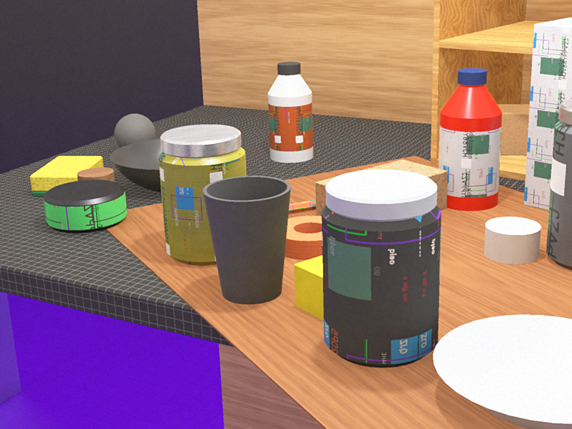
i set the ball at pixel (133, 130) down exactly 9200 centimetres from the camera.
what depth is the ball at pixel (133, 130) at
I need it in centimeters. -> About 116.8 centimetres, going by the photo. Is 9200 centimetres a typo?
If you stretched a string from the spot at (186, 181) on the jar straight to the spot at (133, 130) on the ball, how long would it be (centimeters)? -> Straight line: 42.4 centimetres.
